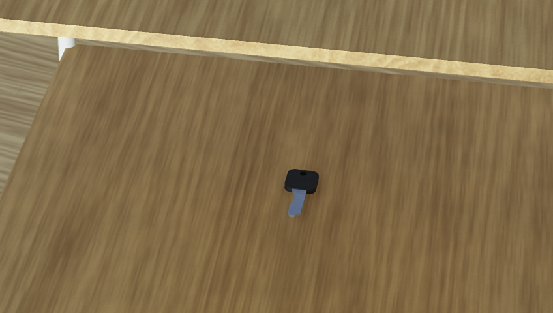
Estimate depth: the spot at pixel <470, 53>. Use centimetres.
~69.7 cm
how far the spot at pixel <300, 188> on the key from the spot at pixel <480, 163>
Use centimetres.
~11 cm
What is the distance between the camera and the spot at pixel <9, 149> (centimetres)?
~281.2 cm
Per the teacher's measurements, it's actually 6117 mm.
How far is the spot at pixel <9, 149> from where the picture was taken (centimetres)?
611.7 cm
